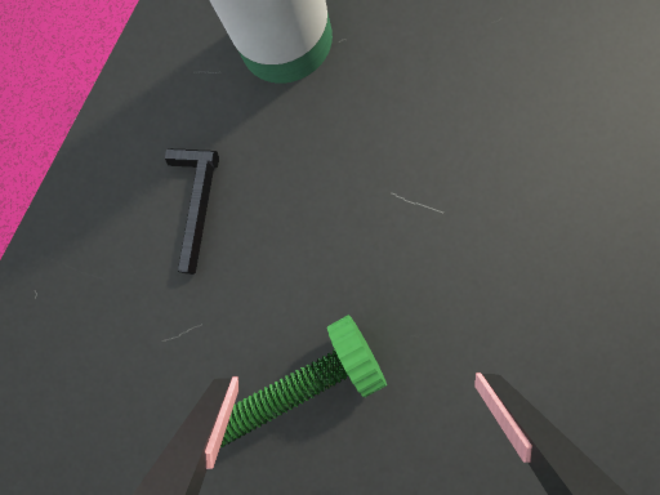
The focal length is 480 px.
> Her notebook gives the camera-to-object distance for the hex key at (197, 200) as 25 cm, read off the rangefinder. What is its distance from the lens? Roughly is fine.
25 cm
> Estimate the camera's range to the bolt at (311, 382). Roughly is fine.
About 21 cm
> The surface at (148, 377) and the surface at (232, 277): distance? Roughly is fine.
About 7 cm
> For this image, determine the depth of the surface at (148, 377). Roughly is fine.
About 24 cm
